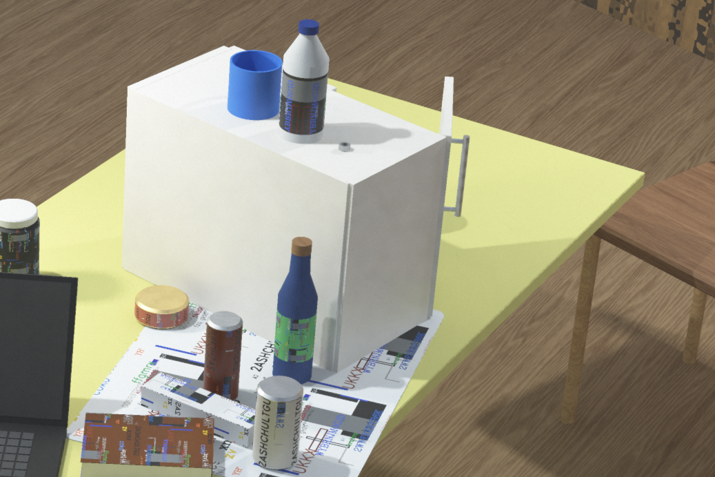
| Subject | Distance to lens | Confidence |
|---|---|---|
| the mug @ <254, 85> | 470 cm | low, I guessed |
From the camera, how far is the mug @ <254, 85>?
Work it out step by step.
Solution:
Actual size ≈ 7.9 cm
Endpoints: (228, 83), (280, 86)
Size in the image = √((280 - 228)² + (86 - 83)²) = 52 px
Focal length ≈ 2350 px
Distance = focal length × actual size / size in the image = 2350 × 7.9 / 52 = 357.0 cm
